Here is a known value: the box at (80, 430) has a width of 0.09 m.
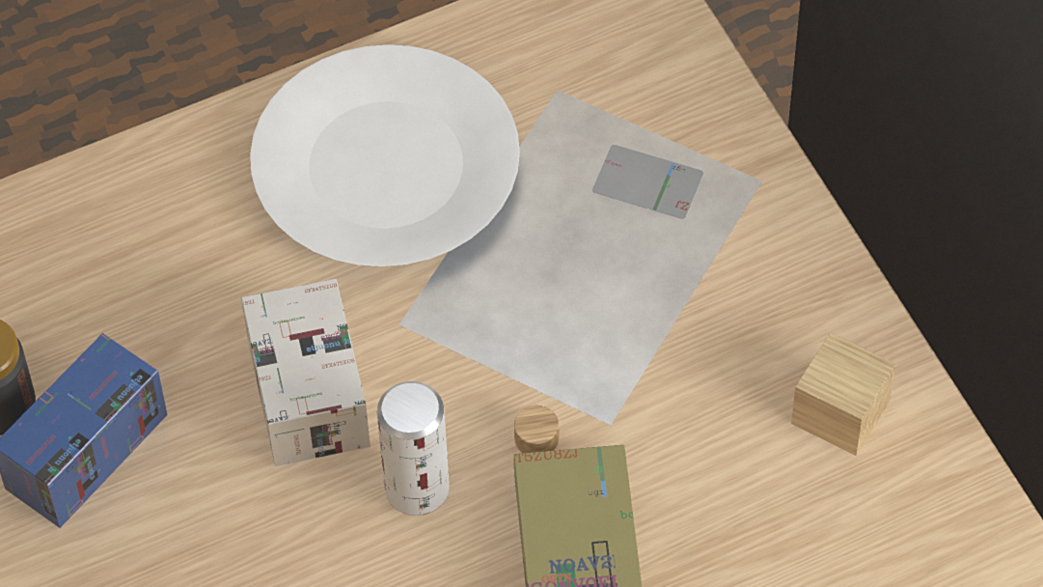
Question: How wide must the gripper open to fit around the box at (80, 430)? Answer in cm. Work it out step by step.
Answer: True size ~ 9.0 cm (your figure)
There's nothing to calculate: the width is 9.0 cm.
